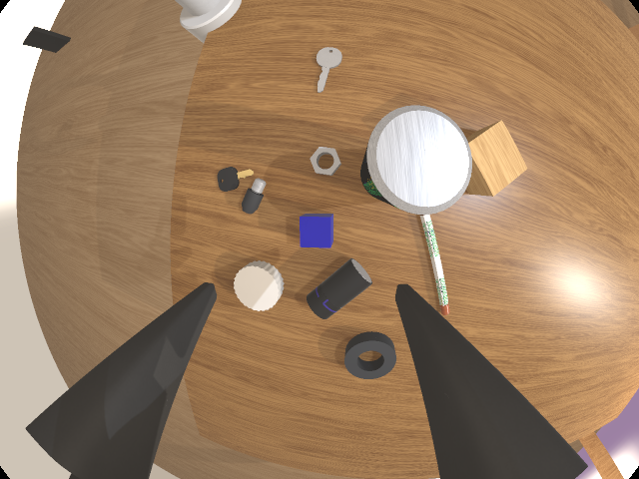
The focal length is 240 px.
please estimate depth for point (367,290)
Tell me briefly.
About 25.5 centimetres from the camera.
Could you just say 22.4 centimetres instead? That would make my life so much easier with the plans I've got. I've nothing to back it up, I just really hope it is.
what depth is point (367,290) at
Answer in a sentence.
It's roughly 25.5 centimetres from the lens.
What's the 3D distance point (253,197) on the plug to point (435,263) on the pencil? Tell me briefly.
About 19.7 centimetres apart.
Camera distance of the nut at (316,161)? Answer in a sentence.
It's about 22.2 centimetres away.
